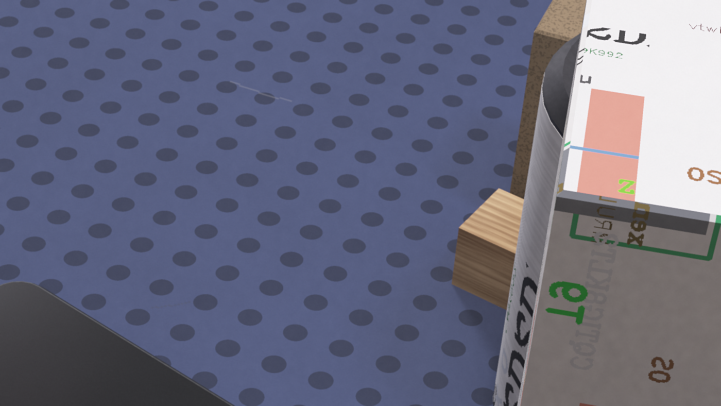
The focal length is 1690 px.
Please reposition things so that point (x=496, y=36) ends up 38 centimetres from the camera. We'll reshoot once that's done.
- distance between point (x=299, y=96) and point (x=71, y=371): 15.3 centimetres
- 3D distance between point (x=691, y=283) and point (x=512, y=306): 17.7 centimetres
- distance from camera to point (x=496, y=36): 59.6 centimetres
